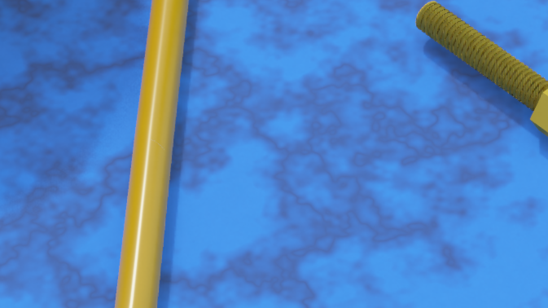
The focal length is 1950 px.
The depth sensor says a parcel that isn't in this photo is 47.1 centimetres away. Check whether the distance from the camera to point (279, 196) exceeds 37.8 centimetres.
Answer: No
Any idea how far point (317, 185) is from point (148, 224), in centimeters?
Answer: 3.1 centimetres
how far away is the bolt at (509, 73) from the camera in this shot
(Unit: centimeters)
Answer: 33.6 centimetres
